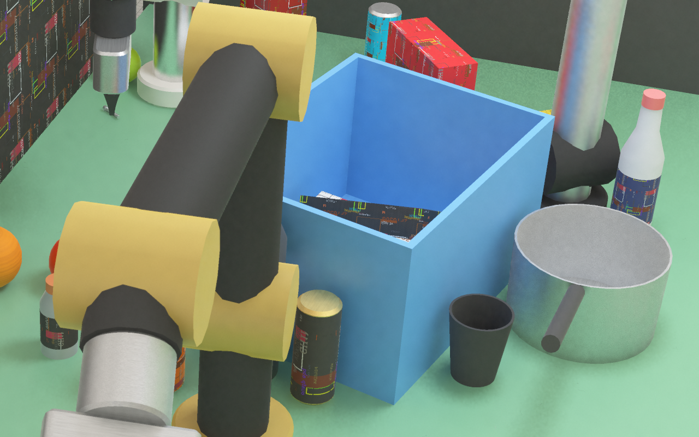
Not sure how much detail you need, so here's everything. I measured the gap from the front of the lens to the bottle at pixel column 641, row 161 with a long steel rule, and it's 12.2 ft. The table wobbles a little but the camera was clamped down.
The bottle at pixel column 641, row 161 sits 12.2 ft from the camera.
